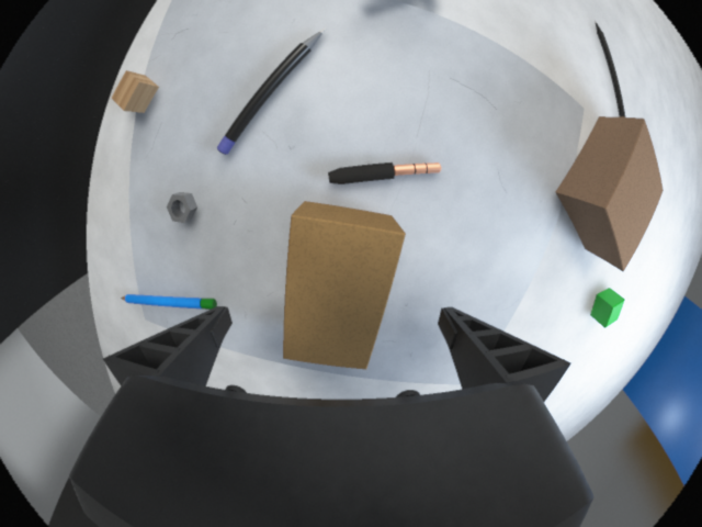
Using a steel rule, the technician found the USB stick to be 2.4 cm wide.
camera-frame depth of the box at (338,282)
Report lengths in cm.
around 12.8 cm
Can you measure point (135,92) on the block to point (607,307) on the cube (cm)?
around 47.2 cm
